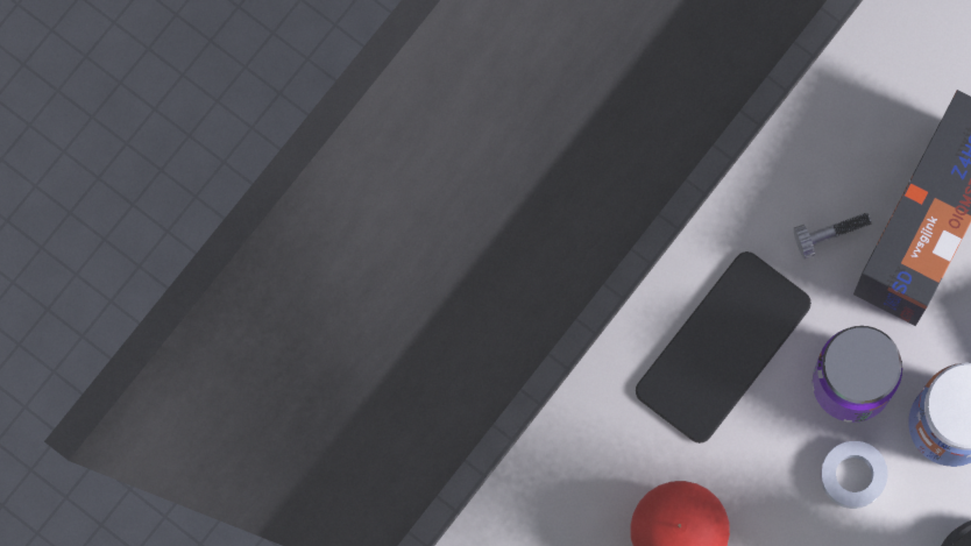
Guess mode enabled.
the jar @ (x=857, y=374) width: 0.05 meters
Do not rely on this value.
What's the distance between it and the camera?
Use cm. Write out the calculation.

Physical span ≈ 6.8 cm
Edges: (822, 350), (892, 396)
Span in pixels = √((892 − 822)² + (396 − 350)²) = 84 px
Focal length ≈ 1990 px
Depth = focal length × physical span ÷ span in pixels = 1990 × 6.8 ÷ 84 = 161.1 cm
